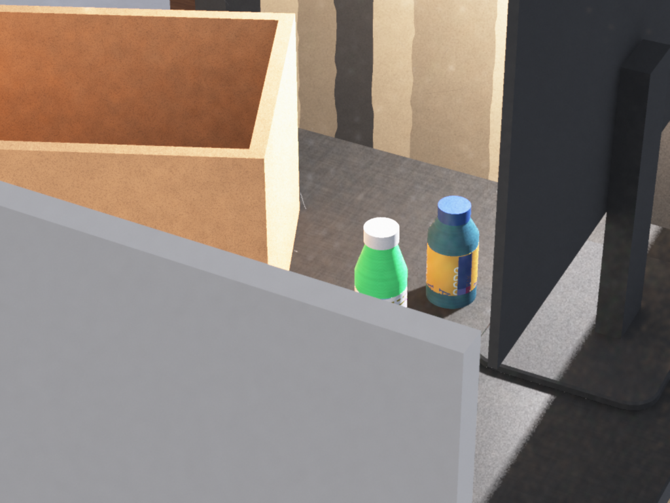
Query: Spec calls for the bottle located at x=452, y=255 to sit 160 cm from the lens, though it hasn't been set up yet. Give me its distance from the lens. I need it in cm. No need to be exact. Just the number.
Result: 156
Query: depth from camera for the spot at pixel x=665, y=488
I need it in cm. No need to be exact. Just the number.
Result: 139
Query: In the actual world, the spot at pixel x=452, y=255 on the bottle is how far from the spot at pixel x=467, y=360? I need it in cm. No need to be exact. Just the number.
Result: 75
